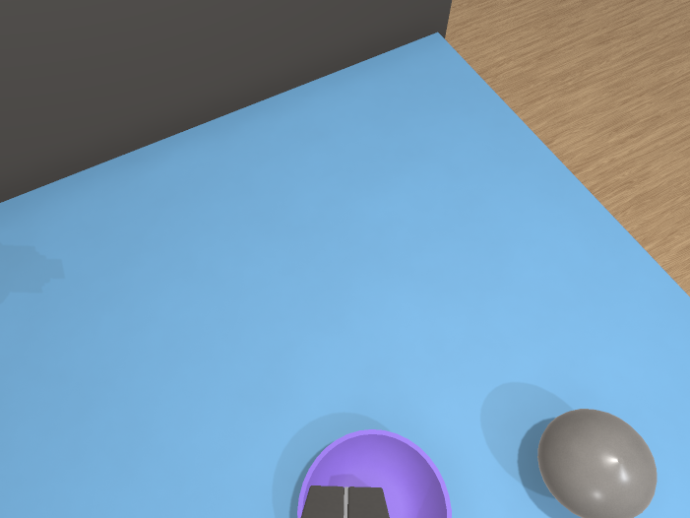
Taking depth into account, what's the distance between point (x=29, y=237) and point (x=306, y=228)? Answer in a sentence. Going straight from point (x=29, y=237) to point (x=306, y=228) covers 9.8 in.
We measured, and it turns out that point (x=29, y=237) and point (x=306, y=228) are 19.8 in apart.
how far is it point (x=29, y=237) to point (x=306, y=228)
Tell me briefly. Straight-line distance, point (x=29, y=237) to point (x=306, y=228): 19.8 in.
